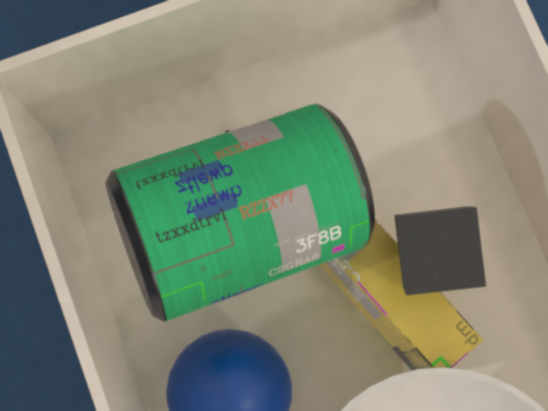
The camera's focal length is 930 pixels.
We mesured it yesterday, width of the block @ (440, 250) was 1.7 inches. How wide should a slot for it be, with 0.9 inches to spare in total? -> That comes to 2.6 inches.
